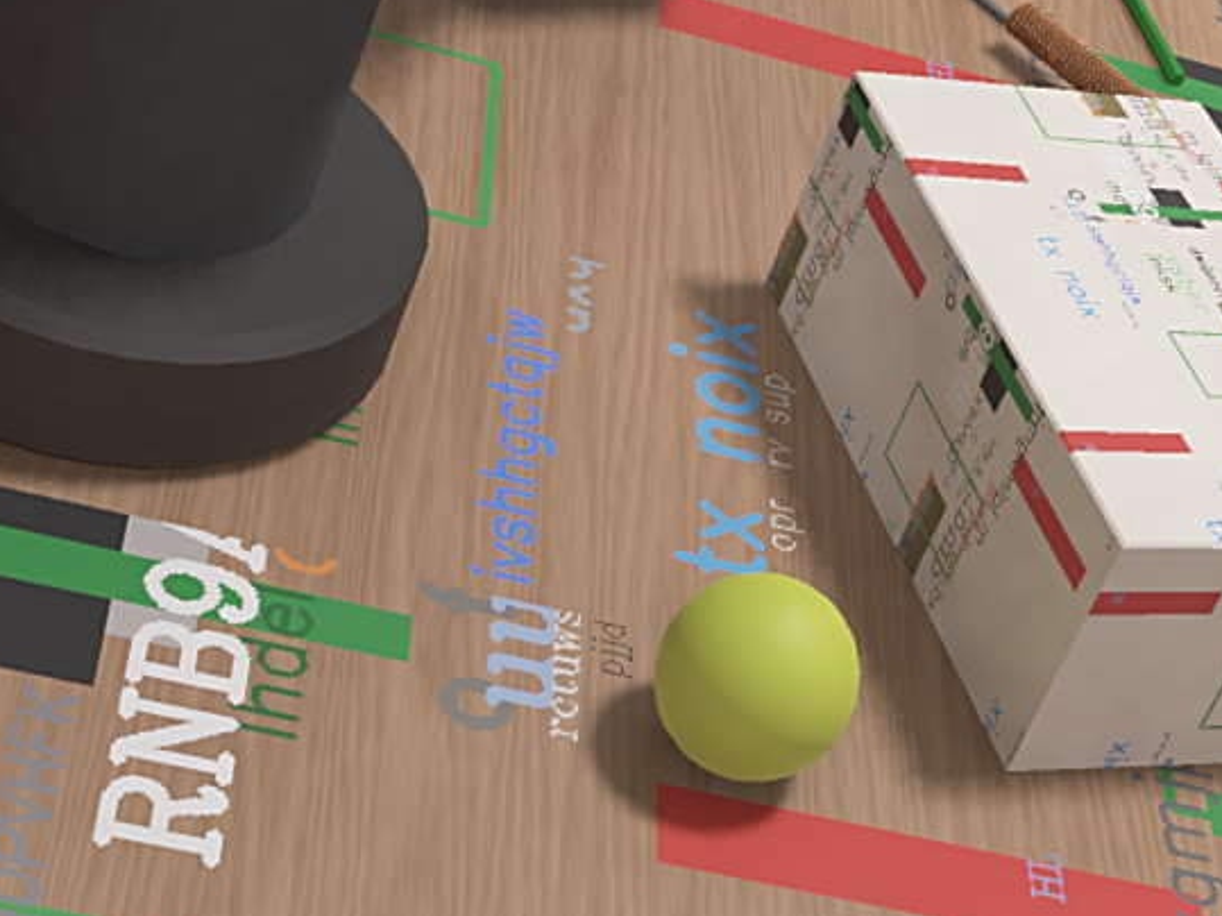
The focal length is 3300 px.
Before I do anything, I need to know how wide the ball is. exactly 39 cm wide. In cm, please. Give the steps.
39 cm can't be right, so I'll go by the picture.
Depth: about 63.1 cm
Edge pixels: (665, 631), (847, 722)
Size in the image = sqrt((847 - 665)^2 + (722 - 631)^2) = 203 px
Actual size = depth * size in the image / focal length = 63.1 * 203 / 3300 = 3.9 cm
